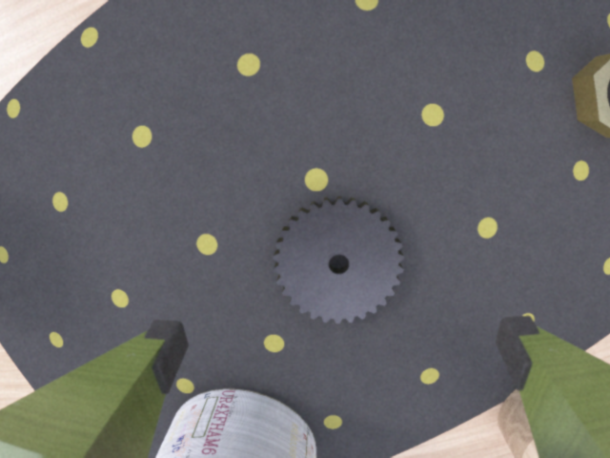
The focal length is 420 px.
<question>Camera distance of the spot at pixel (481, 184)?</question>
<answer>That's 0.157 m.</answer>
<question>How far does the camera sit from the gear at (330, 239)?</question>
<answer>0.158 m or so.</answer>
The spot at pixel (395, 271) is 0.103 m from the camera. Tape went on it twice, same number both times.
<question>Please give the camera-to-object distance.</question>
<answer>0.103 m, as you mentioned.</answer>
